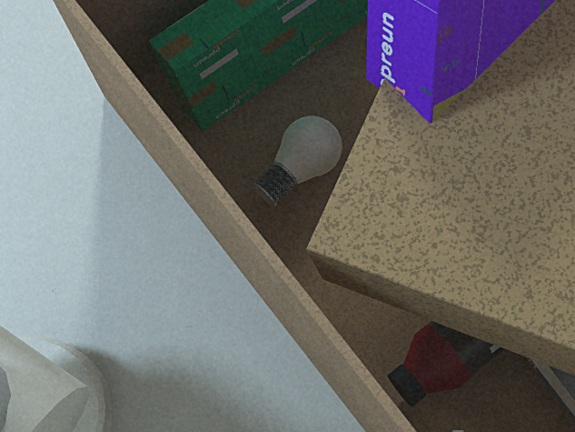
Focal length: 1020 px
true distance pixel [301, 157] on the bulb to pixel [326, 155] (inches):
0.8
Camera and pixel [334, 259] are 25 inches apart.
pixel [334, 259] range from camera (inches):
25
